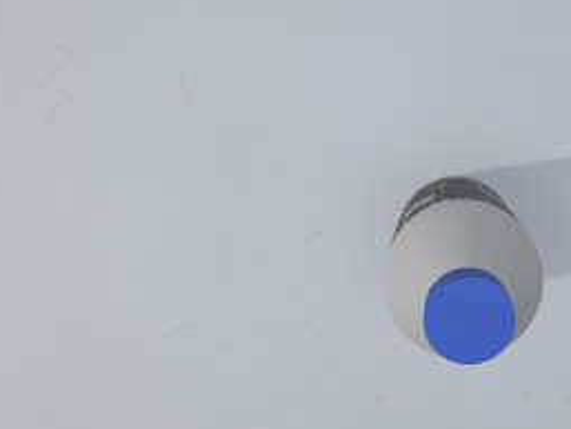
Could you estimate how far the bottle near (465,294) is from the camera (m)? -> 0.199
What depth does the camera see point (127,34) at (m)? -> 0.369
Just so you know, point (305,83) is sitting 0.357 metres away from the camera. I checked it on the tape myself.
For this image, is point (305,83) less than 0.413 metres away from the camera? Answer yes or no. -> Yes.
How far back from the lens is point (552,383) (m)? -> 0.352
